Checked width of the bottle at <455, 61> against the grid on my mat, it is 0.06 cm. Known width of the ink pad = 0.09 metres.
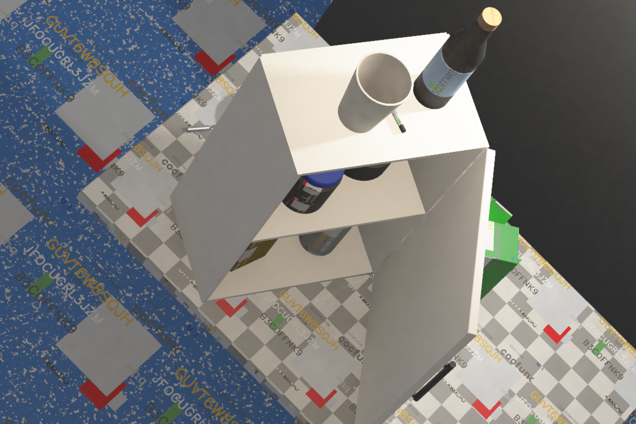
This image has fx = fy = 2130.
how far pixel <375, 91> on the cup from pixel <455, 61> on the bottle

0.14 metres

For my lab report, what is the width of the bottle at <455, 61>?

I think there's been a mix-up: it looks like 0.06 metres, not 0.06 cm.

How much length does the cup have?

0.13 metres

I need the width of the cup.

0.08 metres

